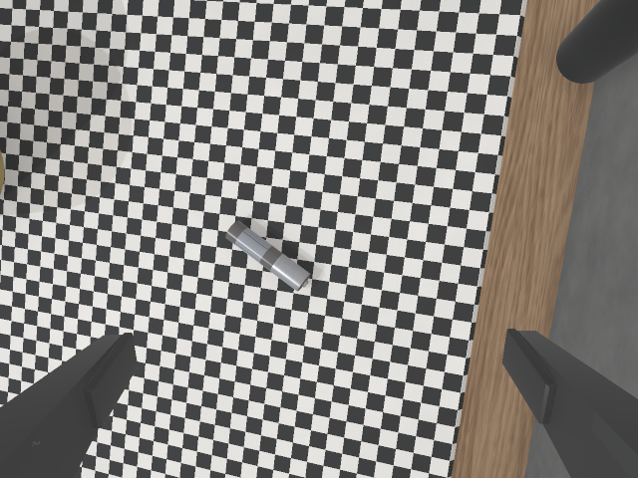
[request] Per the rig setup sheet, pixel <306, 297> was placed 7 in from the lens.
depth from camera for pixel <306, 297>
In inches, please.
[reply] 7 in
